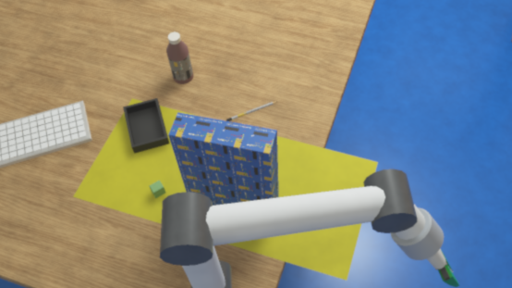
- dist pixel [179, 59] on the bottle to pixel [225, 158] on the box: 45 centimetres
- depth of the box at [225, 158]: 105 centimetres
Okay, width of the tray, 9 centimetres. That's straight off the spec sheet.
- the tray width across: 9 centimetres
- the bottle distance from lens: 138 centimetres
